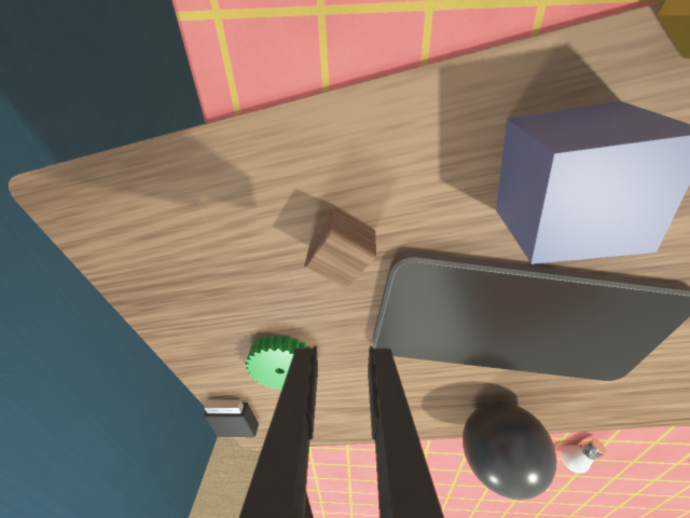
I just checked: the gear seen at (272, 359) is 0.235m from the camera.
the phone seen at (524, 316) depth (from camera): 0.2m
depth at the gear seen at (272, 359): 0.235m
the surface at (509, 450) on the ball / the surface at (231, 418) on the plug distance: 0.224m
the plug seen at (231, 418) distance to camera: 0.288m
